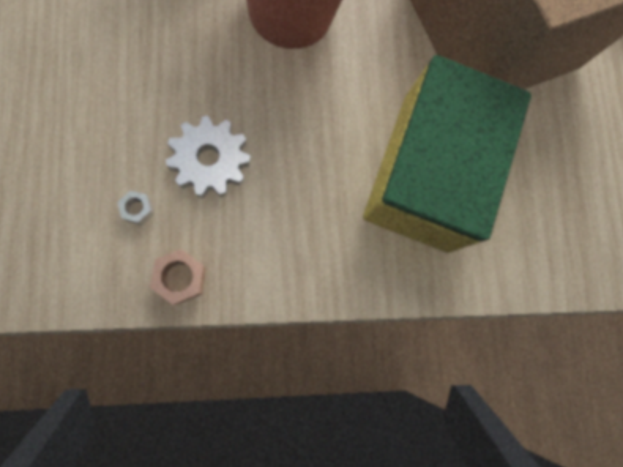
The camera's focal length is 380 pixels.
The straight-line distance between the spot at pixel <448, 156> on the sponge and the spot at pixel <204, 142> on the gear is 0.133 meters.
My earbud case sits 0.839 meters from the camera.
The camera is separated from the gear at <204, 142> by 0.216 meters.
